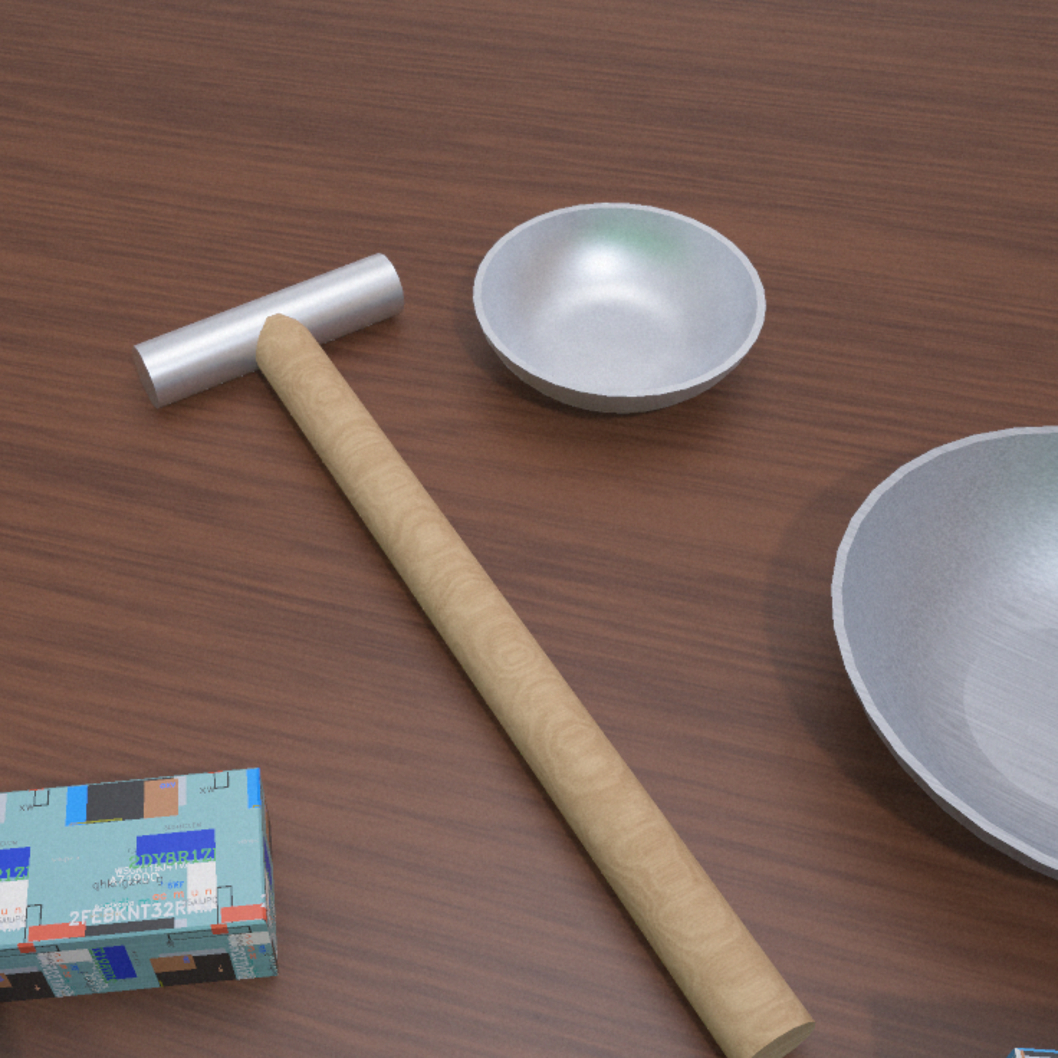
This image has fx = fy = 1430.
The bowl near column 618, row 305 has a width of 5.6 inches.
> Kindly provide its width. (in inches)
Using the given value, 5.6 inches.
